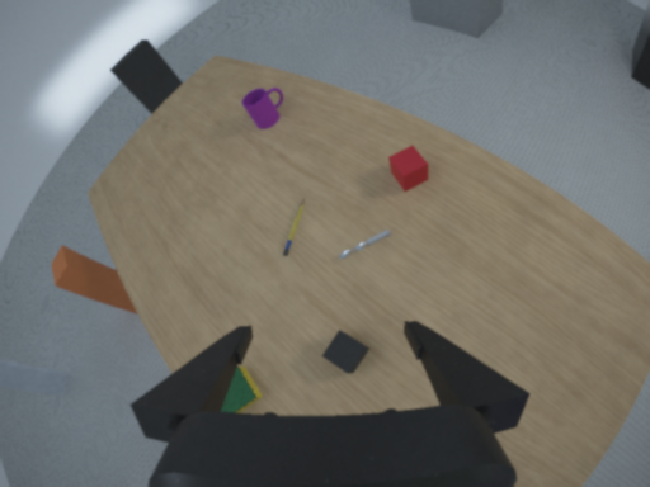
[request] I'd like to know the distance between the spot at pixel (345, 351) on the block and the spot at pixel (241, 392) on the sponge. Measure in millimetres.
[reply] 207mm
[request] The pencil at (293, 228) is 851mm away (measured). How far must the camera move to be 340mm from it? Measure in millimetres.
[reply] 511mm
